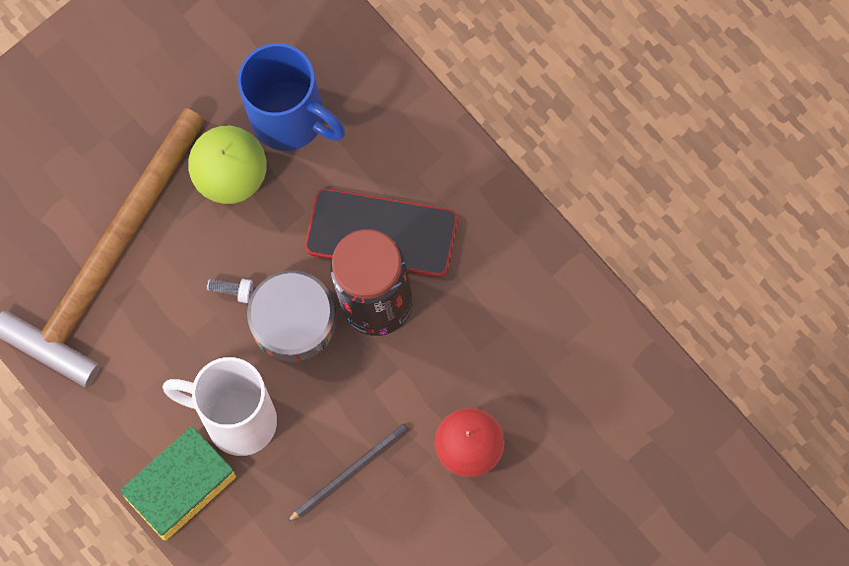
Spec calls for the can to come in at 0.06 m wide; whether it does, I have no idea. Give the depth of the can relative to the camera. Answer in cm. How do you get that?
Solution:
Actual size ≈ 8.5 cm
Endpoints: (250, 329), (333, 302)
Apparent size = √((333 − 250)² + (329 − 302)²) = 87 px
Focal length ≈ 3350 px
Depth = focal length × actual size / apparent size = 3350 × 8.5 / 87 = 327.3 cm
